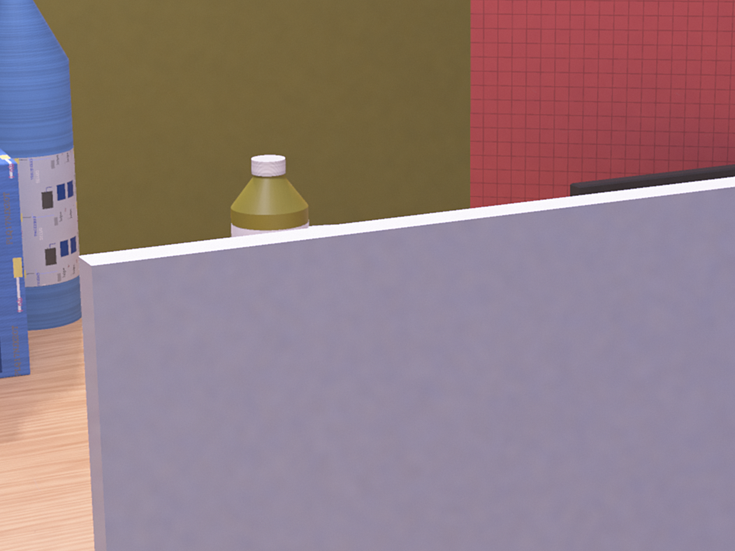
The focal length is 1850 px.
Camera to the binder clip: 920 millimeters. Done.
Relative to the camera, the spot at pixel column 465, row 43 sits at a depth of 2301 millimeters.
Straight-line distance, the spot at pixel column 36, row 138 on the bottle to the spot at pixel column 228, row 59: 601 millimeters.
